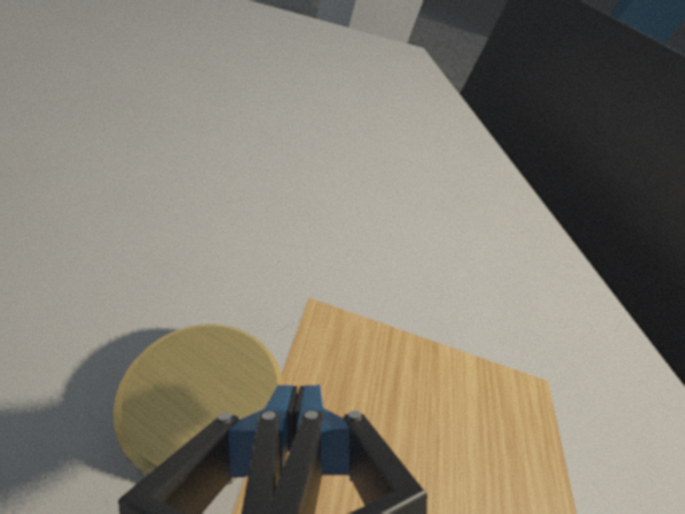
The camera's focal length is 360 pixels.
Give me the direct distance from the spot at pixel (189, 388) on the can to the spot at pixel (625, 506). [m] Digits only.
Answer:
0.304
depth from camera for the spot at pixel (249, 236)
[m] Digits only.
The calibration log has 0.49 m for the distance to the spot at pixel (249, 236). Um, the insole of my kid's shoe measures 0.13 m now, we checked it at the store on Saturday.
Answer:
0.49
